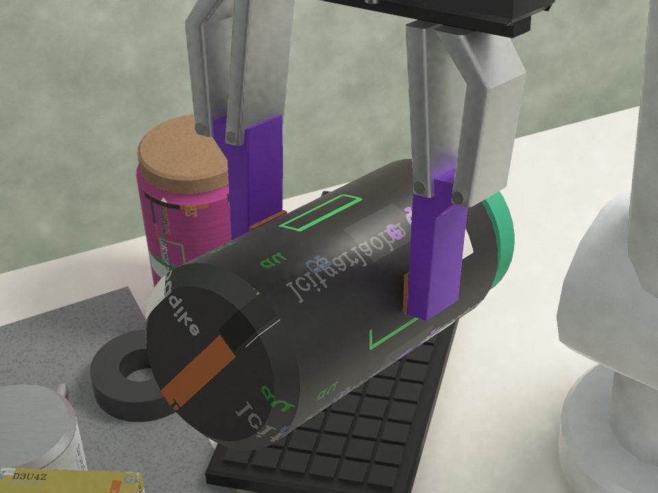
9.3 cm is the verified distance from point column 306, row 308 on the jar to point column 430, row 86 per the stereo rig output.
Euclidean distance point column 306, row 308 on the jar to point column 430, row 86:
9.3 cm
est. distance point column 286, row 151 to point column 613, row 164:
46.5 cm
